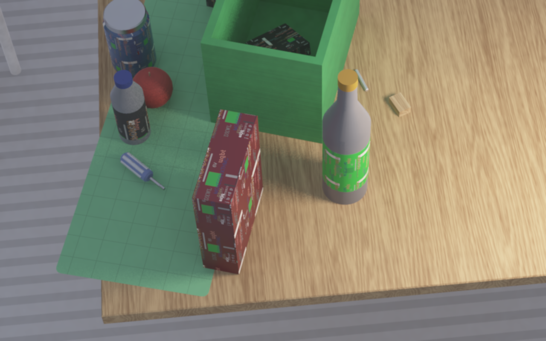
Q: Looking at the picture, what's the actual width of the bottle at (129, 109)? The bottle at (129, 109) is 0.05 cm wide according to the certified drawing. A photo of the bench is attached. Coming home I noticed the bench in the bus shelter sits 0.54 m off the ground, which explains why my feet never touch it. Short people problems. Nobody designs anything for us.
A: It looks closer to 0.05 m, so I'd double-check that 0.05 cm.
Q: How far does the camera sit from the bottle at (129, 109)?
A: 2.06 m
